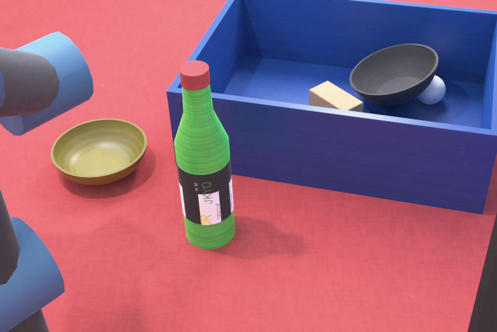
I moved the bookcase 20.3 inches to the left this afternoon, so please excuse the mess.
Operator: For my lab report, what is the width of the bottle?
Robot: 2.3 inches.
